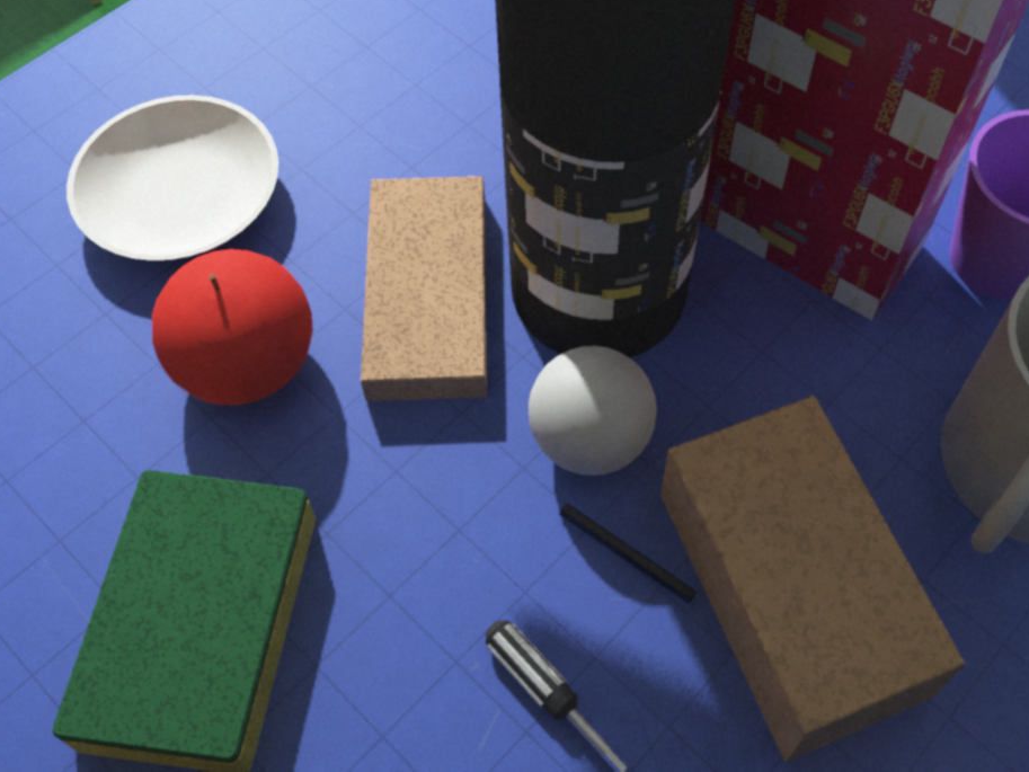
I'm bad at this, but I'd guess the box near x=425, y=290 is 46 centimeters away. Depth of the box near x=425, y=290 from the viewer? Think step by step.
True size ≈ 5.7 cm
Endpoints: (365, 288), (485, 288)
Size in pixels = 485 − 365 = 120 px
Focal length ≈ 1260 px
Depth = focal length × true size ÷ size in pixels = 1260 × 5.7 ÷ 120 = 59.9 cm
